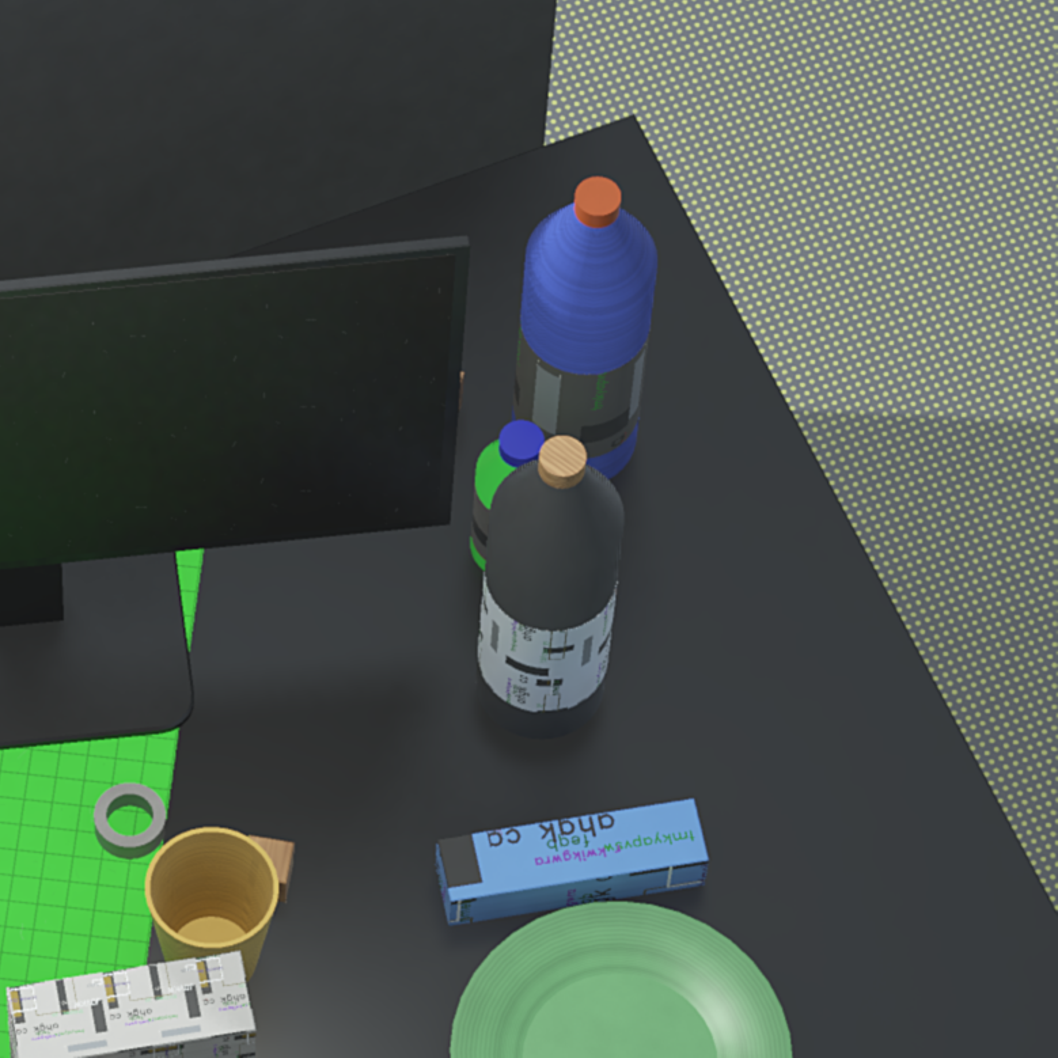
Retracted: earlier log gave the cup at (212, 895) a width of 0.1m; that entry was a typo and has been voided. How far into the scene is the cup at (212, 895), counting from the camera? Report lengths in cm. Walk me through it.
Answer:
True size ~ 8.9 cm
Endpoints: (146, 882), (272, 915)
Size in pixels = sqrt((272 - 146)**2 + (915 - 882)**2) = 130 px
Focal length ~ 6460 px
Distance from the camera = focal length * true size / size in pixels = 6460 * 8.9 / 130 = 442.3 cm
